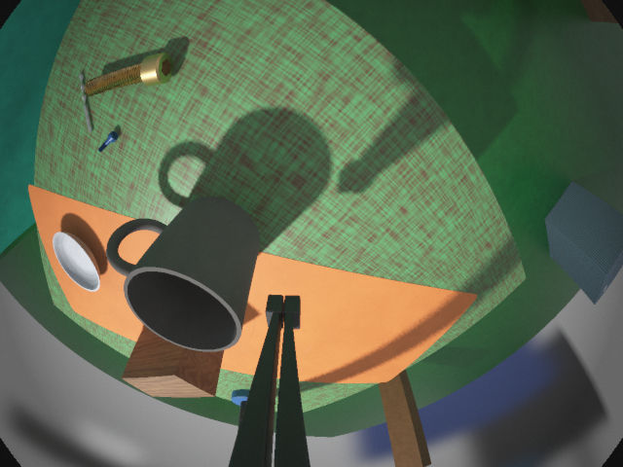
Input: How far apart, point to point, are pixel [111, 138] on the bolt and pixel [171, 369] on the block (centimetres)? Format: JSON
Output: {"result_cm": 23.4}
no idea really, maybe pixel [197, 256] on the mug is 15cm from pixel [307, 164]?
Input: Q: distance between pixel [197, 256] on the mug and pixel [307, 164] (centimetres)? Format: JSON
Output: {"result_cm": 10.5}
